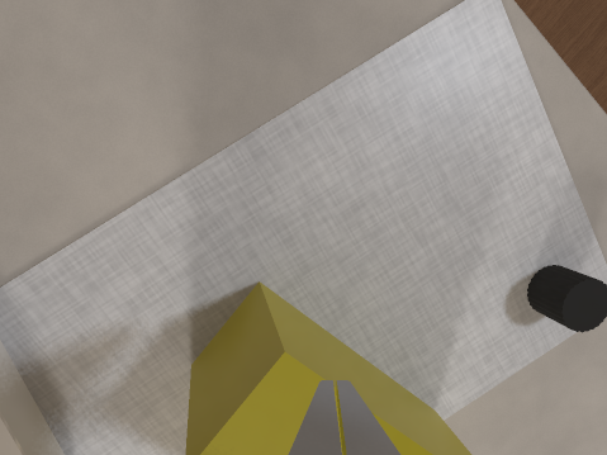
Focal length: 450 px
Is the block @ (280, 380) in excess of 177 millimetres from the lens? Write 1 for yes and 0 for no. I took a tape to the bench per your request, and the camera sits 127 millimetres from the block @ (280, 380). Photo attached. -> 0
